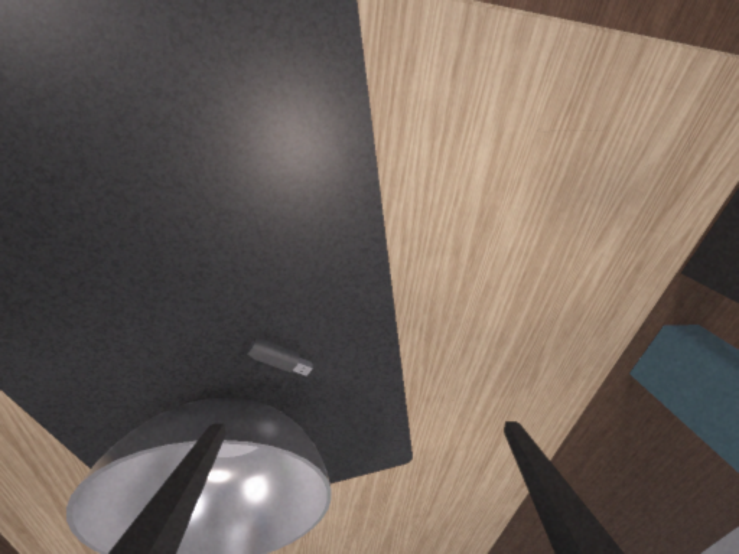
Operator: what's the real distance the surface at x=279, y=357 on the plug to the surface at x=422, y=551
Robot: Straight-line distance, the surface at x=279, y=357 on the plug to the surface at x=422, y=551: 17 in.
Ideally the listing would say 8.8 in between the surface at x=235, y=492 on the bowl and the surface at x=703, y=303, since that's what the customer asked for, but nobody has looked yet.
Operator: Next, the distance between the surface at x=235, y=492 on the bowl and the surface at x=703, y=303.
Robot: The Euclidean distance from the surface at x=235, y=492 on the bowl to the surface at x=703, y=303 measures 75.3 in.
